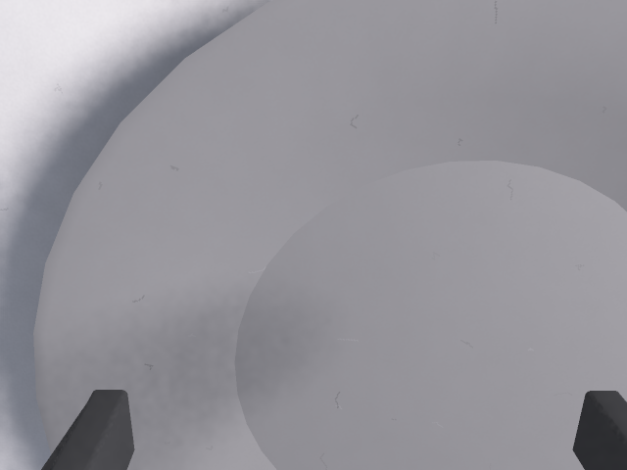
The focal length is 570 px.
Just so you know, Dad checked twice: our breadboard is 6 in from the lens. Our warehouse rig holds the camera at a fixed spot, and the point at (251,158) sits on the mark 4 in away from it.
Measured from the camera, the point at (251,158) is 4 in away.
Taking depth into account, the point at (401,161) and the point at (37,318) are 3 in apart.
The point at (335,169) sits 4 in from the camera.
